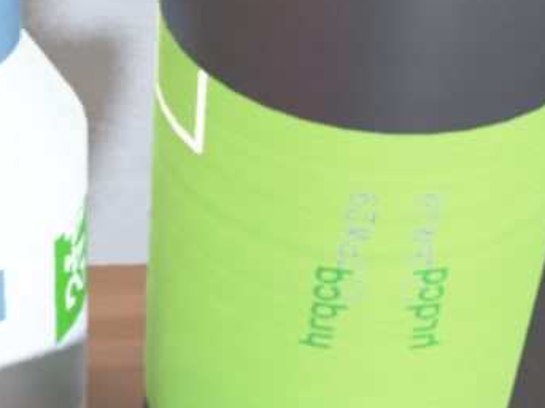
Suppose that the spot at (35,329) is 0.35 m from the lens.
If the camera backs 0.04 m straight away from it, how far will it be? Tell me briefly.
That comes to 0.39 m.
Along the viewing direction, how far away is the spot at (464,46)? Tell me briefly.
Depth: 0.255 m.
